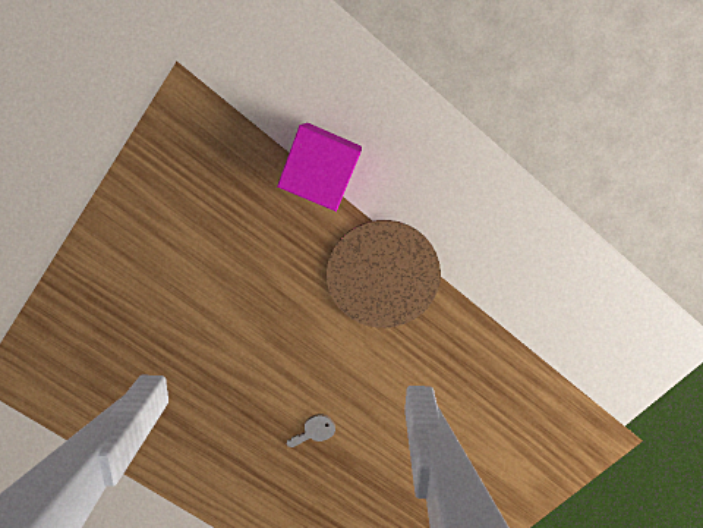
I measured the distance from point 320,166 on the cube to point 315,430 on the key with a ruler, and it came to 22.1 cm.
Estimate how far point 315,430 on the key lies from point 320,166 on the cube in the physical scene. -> 22.1 cm.
